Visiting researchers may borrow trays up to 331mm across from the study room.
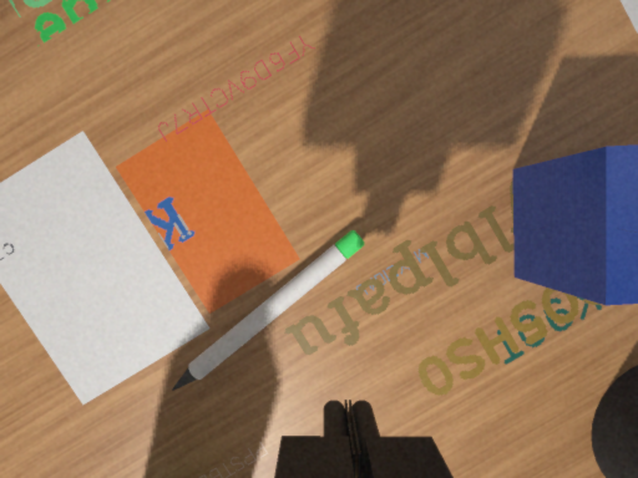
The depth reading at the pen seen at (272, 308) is 169mm.
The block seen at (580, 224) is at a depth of 133mm.
